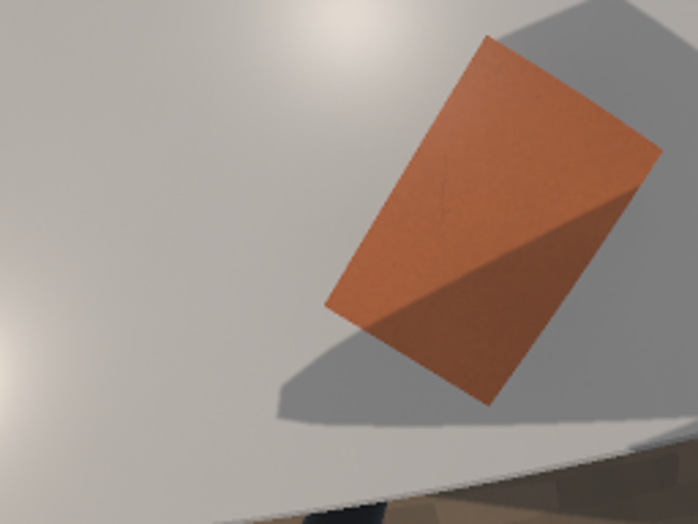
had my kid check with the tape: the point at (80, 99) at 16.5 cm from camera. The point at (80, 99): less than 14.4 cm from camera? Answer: no
